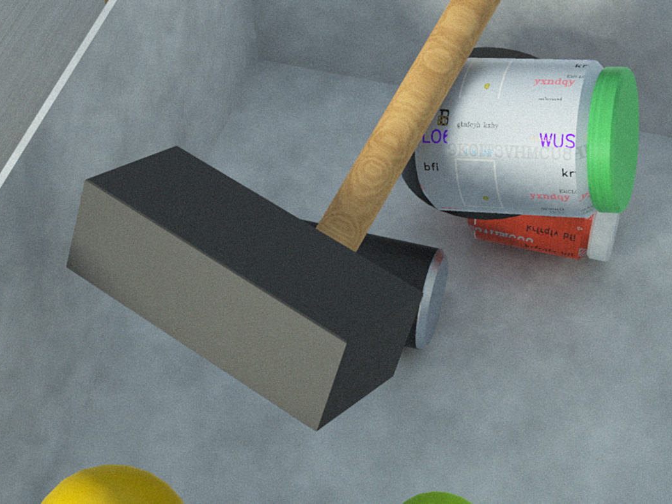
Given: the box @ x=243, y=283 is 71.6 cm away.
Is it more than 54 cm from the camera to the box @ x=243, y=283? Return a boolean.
true
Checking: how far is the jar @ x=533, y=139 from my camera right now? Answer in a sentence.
That's 81.2 cm.
